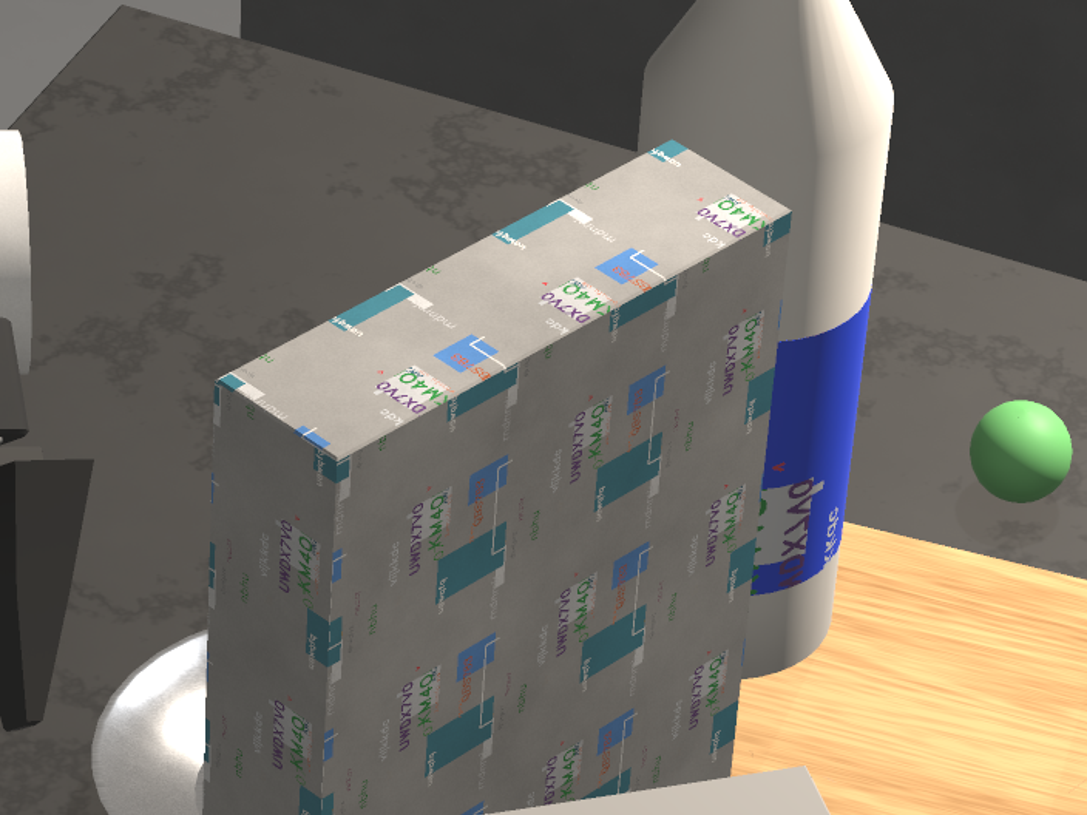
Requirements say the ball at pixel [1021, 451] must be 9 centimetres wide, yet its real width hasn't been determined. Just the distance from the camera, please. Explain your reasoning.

Physical size ≈ 3.9 cm
Edges: (970, 452), (1072, 452)
Size in the image = 1072 − 970 = 102 px
Focal length ≈ 5430 px
Distance = focal length × physical size ÷ size in the image = 5430 × 3.9 ÷ 102 = 207.6 cm
